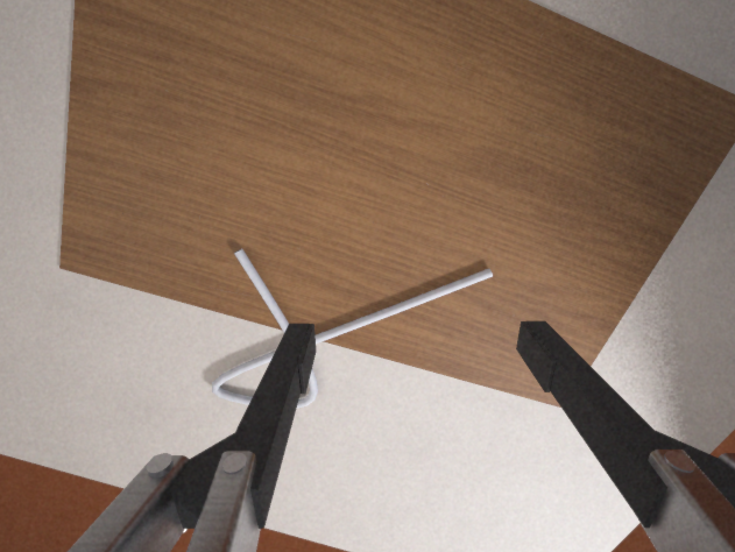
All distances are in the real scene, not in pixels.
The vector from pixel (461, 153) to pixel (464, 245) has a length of 6.1 centimetres.
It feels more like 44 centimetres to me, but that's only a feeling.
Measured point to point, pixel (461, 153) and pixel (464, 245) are 6.1 centimetres apart.
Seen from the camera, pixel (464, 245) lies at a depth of 24.5 centimetres.
